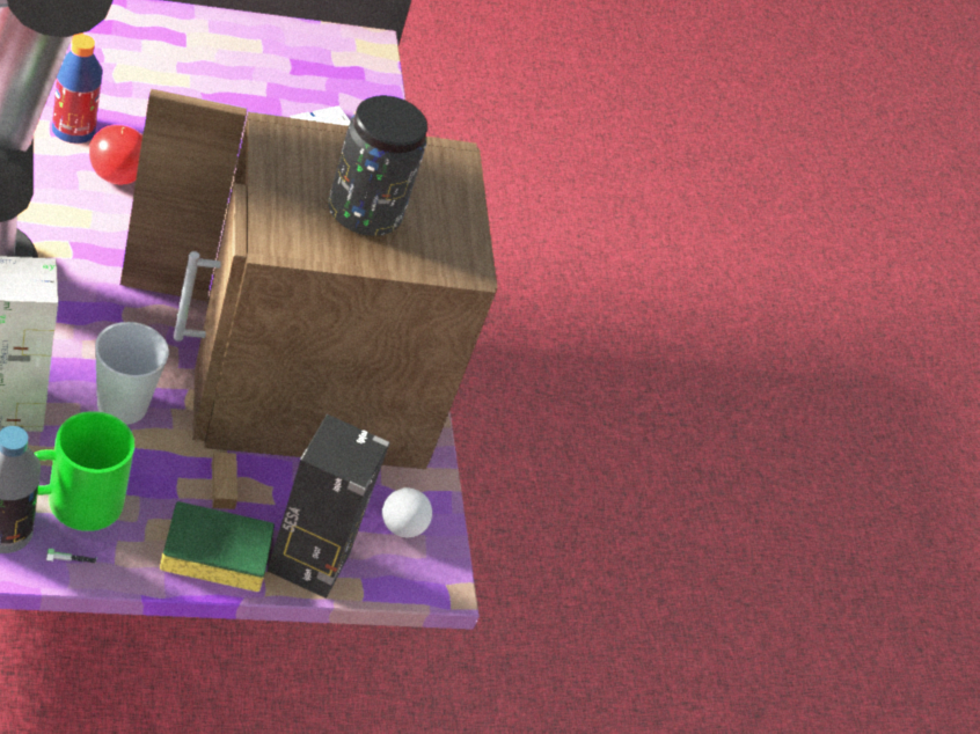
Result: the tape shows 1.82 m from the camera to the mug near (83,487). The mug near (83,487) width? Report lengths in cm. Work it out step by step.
Distance = 182.0 cm (as stated)
Opposite edges: (53, 464), (128, 478)
Apparent size = √((128 − 53)² + (478 − 464)²) = 76 px
Focal length ≈ 1700 px
Real size = distance × apparent size / focal length = 182.0 × 76 / 1700 = 8.1 cm
